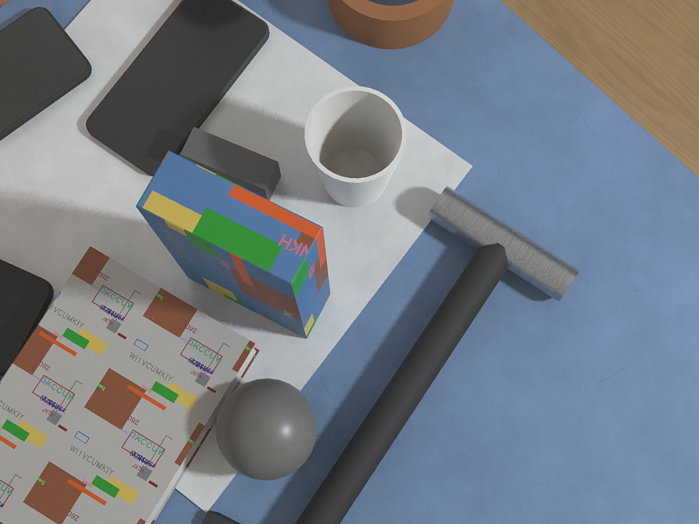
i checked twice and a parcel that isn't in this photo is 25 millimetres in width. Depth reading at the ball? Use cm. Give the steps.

Actual span ≈ 6.5 cm
Edges: (216, 429), (316, 429)
Span in the image = 316 − 216 = 100 px
Focal length ≈ 1030 px
Depth = focal length × actual span / span in the image = 1030 × 6.5 / 100 = 67.0 cm
